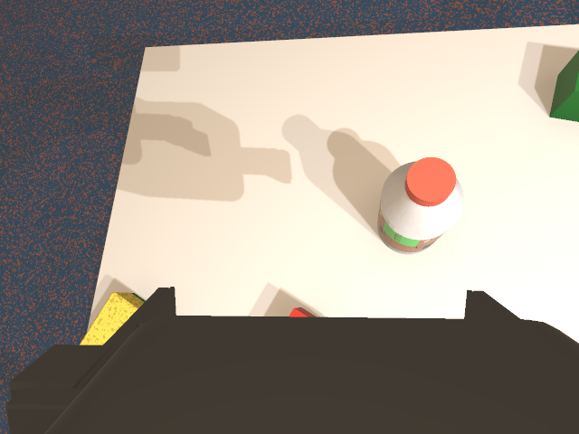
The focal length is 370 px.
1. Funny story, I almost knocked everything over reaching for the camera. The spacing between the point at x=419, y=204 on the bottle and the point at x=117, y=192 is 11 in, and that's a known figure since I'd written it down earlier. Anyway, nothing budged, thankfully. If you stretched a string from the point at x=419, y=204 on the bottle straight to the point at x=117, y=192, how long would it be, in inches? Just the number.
11
